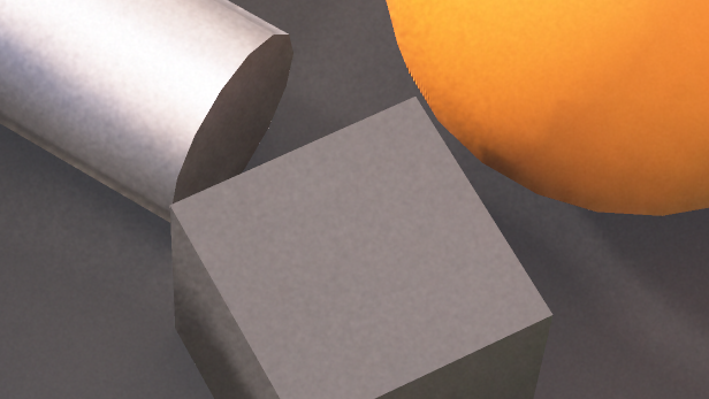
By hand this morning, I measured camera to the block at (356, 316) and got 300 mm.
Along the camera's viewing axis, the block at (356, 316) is 300 mm out.
